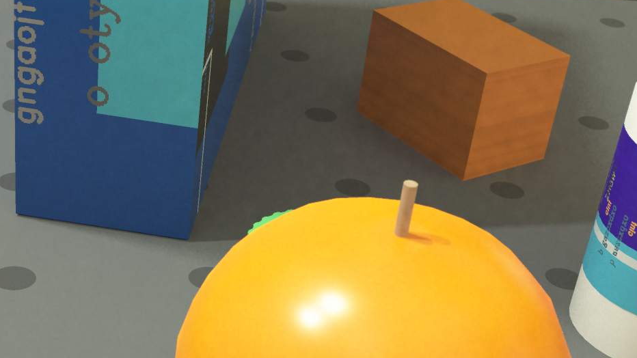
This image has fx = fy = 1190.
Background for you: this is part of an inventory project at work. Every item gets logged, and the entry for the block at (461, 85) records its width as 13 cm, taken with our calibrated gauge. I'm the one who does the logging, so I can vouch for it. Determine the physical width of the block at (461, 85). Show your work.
Physical size ≈ 13.0 cm (as stated)
No estimate is needed, so the answer is 13.0 cm.
